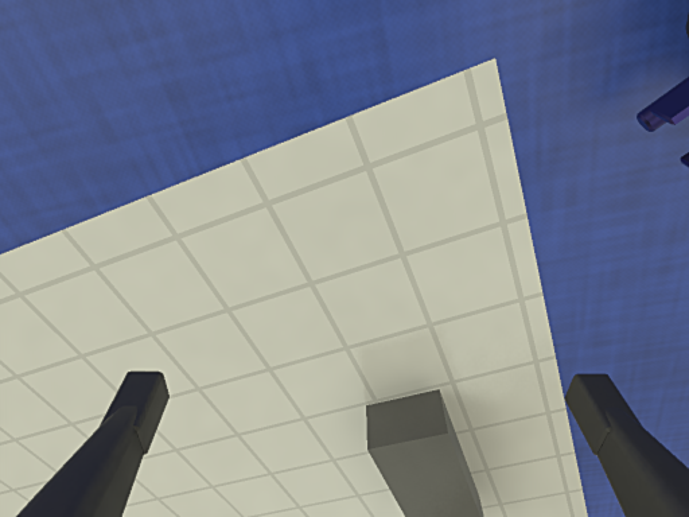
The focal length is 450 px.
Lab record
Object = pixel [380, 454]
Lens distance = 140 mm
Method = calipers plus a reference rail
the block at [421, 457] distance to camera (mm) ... 140
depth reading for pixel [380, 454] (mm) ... 140
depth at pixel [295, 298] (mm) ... 127
